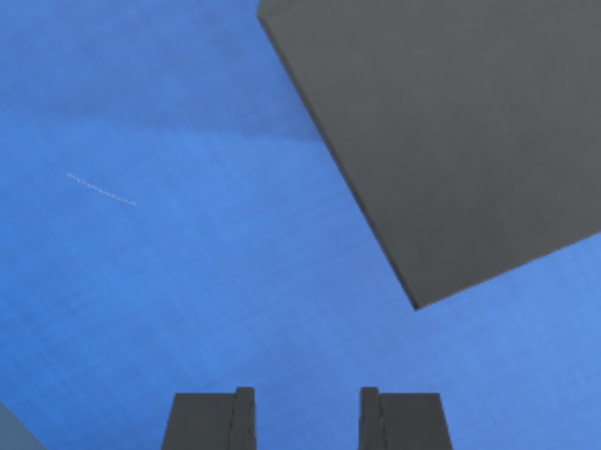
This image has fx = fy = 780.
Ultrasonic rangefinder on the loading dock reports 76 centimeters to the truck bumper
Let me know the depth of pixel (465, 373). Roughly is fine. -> Roughly 16 centimeters.
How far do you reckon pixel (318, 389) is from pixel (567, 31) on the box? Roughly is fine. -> Roughly 10 centimeters.
